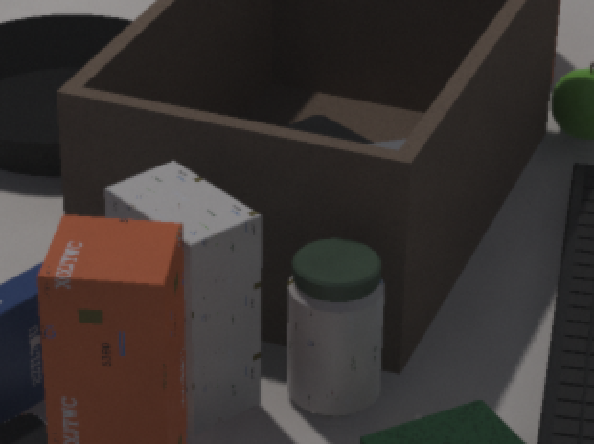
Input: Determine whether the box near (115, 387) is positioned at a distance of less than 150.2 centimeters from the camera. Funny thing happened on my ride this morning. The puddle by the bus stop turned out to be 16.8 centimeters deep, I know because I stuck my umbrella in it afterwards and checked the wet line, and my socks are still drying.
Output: yes
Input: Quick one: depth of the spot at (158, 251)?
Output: 110.6 centimeters
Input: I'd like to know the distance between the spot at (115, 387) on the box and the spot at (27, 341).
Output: 18.7 centimeters
